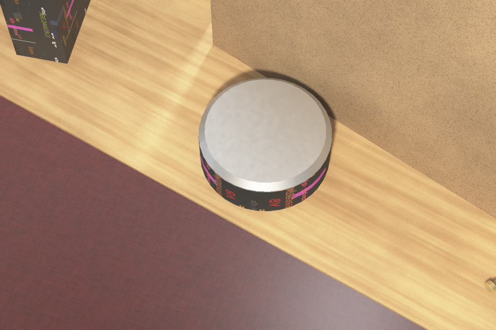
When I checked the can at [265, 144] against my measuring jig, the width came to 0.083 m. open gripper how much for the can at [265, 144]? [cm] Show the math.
True span = 8.3 cm (from the question)
No estimate is needed, so the answer is 8.3 cm.
